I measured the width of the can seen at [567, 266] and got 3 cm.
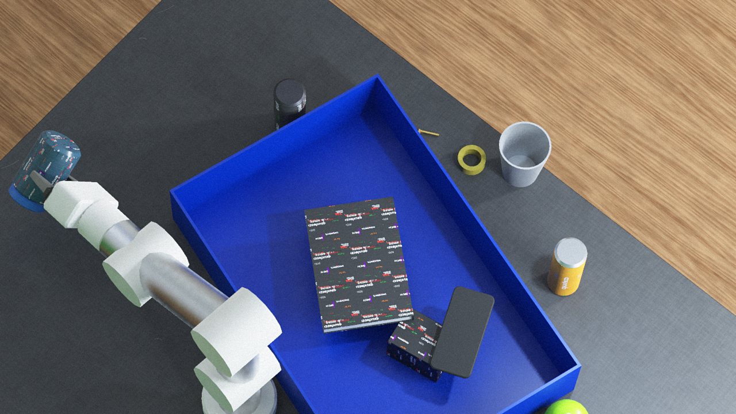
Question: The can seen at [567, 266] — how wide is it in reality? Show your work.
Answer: Actual span = 3.0 cm (your figure)
Answer: 3.0 cm
